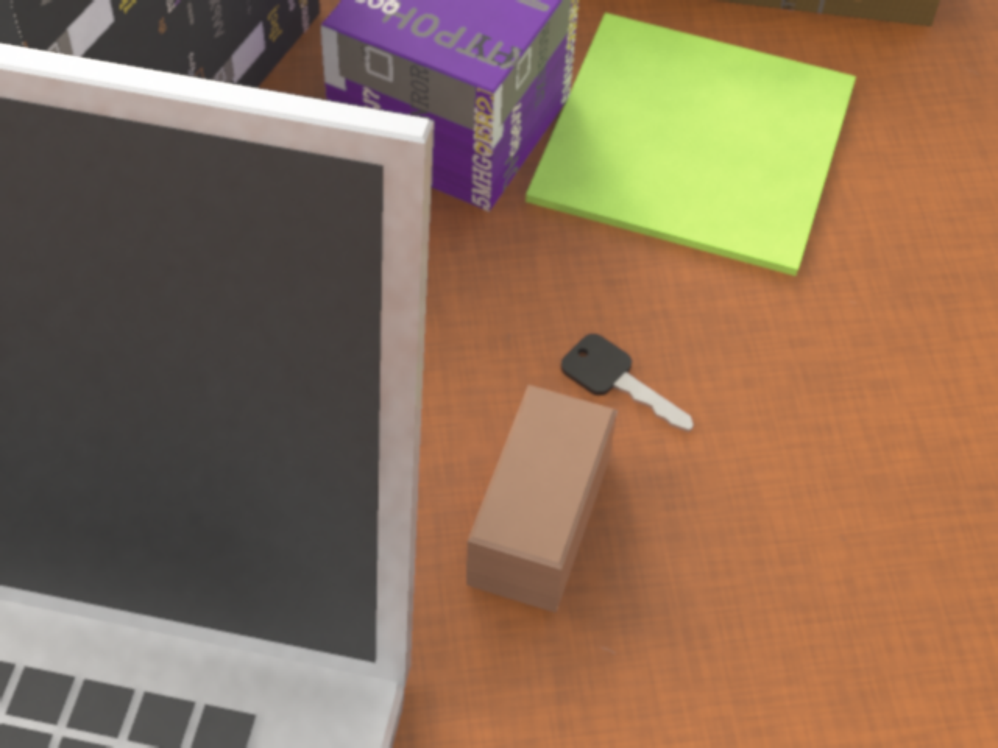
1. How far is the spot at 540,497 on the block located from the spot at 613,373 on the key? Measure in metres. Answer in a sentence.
As the crow flies, the spot at 540,497 on the block to the spot at 613,373 on the key is 0.079 m.
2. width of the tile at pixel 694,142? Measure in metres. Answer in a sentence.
Edge to edge, the tile at pixel 694,142 spans 0.105 m.
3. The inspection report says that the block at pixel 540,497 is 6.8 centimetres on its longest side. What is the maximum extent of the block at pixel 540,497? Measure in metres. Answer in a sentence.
The longest visible dimension of the block at pixel 540,497 is 0.068 m.
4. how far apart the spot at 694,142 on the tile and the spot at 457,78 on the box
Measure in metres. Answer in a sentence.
The Euclidean distance from the spot at 694,142 on the tile to the spot at 457,78 on the box measures 0.113 m.
